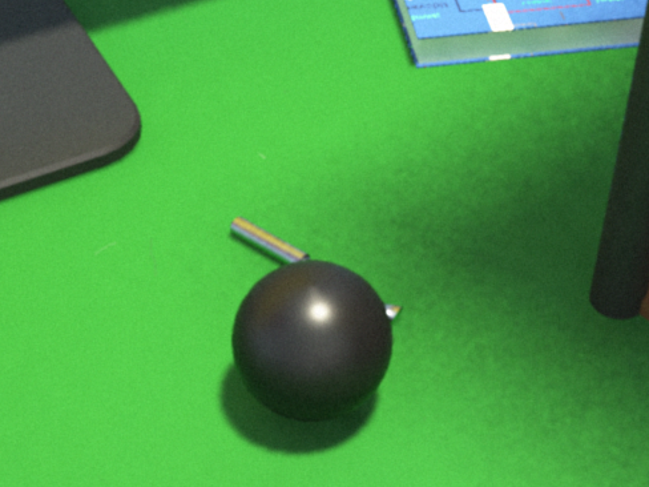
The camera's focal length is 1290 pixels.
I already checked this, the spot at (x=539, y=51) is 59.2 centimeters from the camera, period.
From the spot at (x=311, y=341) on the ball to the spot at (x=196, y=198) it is 13.8 centimeters.
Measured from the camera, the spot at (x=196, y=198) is 52.3 centimeters away.
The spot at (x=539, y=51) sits 59.2 centimeters from the camera.
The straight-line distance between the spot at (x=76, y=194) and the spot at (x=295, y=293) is 15.2 centimeters.
